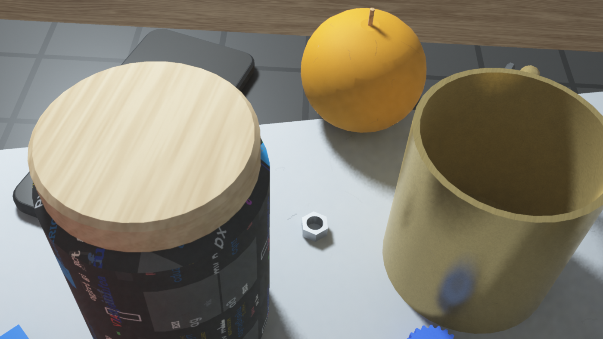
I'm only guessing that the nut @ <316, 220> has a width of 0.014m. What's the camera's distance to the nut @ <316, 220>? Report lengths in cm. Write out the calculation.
Physical size: about 1.3 cm
Endpoints: (301, 226), (327, 226)
Size in the image = 327 - 301 = 26 px
Focal length: about 660 px
Depth = focal length * physical size / size in the image = 660 * 1.3 / 26 = 33.0 cm
